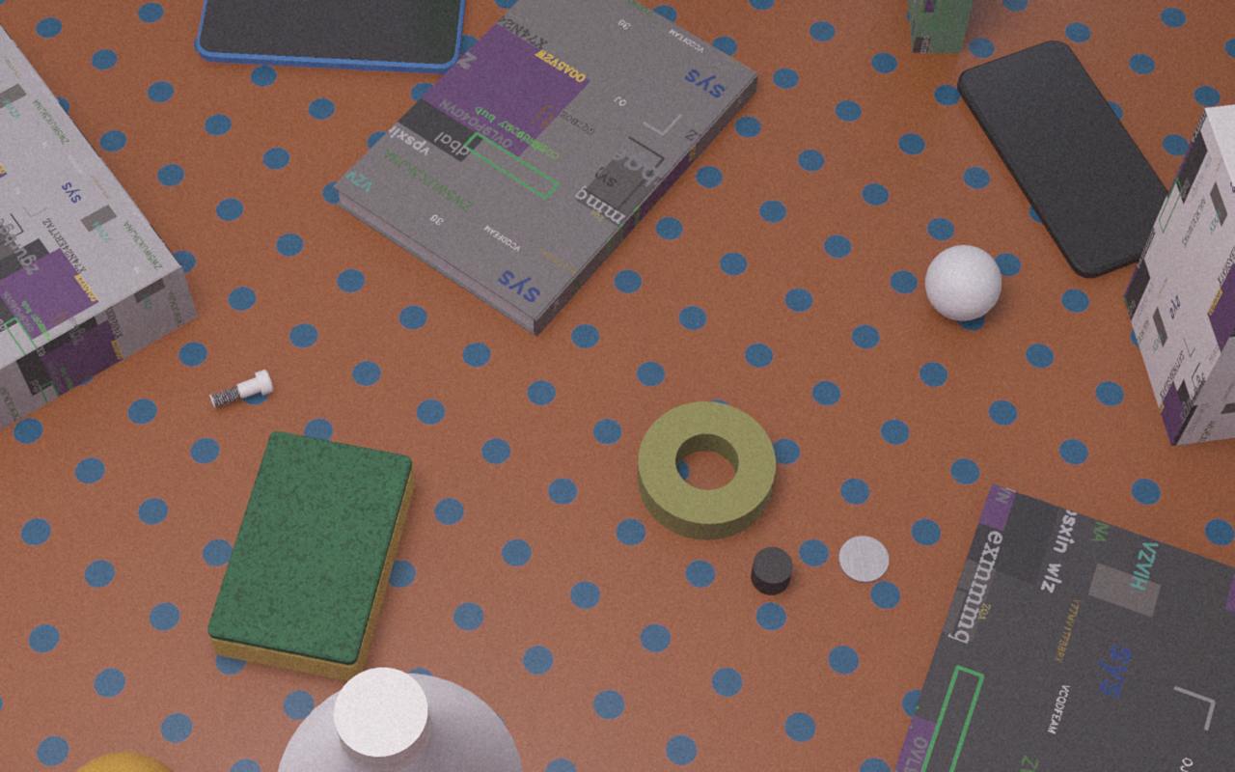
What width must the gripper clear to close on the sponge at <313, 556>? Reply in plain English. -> Measured across, the sponge at <313, 556> comes to 0.076 m.
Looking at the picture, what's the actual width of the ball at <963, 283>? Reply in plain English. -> The span of the ball at <963, 283> from edge to edge is 0.039 m.
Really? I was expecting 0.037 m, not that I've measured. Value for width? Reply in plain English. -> The width of the ball at <963, 283> is 0.039 m.
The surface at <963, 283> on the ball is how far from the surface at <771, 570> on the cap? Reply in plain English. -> The vector from the surface at <771, 570> on the cap to the surface at <963, 283> on the ball has a length of 0.187 m.
